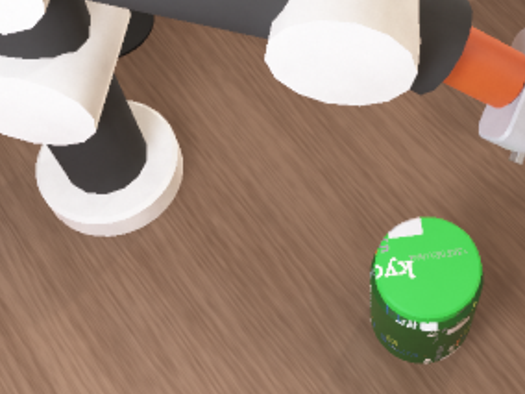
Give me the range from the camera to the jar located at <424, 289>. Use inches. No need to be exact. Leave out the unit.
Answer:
25
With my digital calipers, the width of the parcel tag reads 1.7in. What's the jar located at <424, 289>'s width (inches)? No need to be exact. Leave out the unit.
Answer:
3
